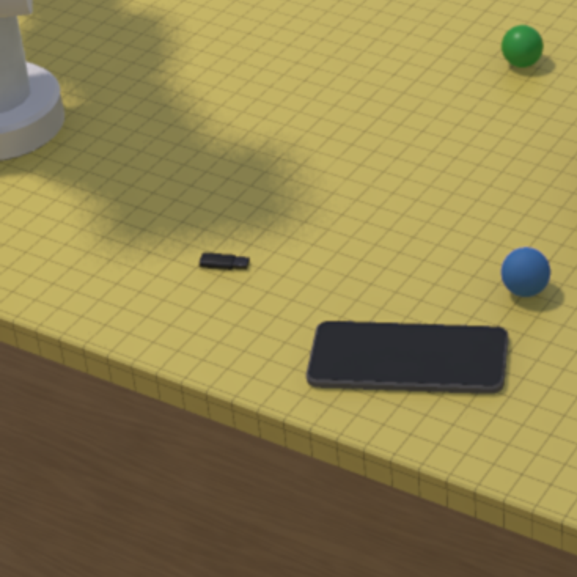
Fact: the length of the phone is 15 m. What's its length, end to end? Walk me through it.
15 m can't be right, so I'll go by the picture.
Distance from the camera ≈ 149.0 cm
Edge pixels: (311, 353), (505, 360)
Size in the image = sqrt((505 - 311)^2 + (360 - 353)^2) = 194 px
Focal length ≈ 1950 px
Real size = distance from the camera * size in the image / focal length = 149.0 * 194 / 1950 = 14.8 cm
